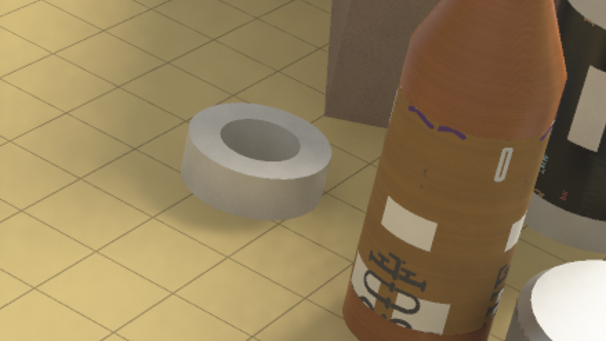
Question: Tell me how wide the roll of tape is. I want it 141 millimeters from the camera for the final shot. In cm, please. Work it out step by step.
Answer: Depth ≈ 77.0 cm
Opposite edges: (186, 147), (326, 175)
Size in pixels = √((326 - 186)² + (175 - 147)²) = 143 px
Focal length ≈ 1990 px
Actual size = depth × size in pixels / focal length = 77.0 × 143 / 1990 = 5.5 cm
